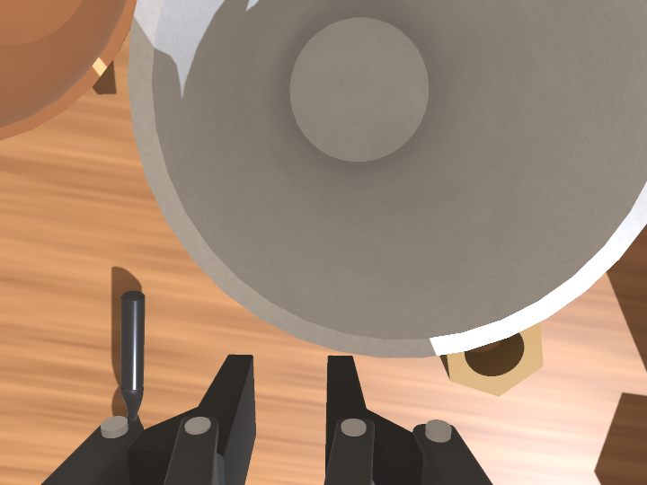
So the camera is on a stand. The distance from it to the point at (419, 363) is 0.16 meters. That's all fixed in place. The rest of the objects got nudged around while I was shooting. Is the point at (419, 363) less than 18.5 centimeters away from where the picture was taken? yes
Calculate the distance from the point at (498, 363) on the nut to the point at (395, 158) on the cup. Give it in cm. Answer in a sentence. As the crow flies, the point at (498, 363) on the nut to the point at (395, 158) on the cup is 6.7 centimeters.
